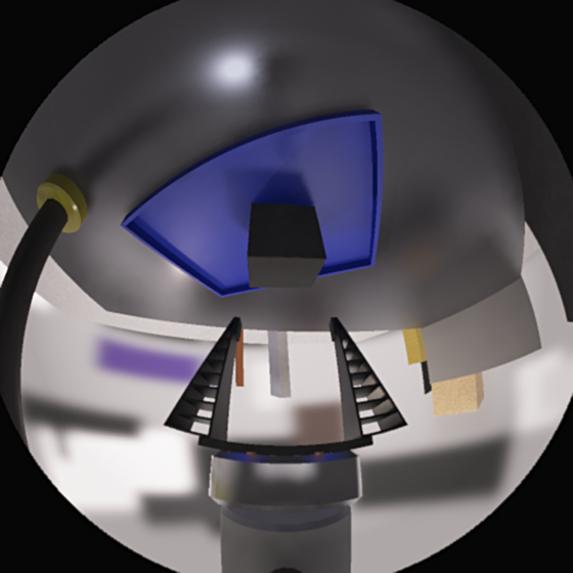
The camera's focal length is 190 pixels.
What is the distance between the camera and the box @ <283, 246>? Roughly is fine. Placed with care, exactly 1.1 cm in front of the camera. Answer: It looks closer to 15 cm, so I'd double-check that 1.1 cm.
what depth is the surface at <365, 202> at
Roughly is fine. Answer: About 18 cm.
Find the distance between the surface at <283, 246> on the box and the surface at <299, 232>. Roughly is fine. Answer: 2 cm
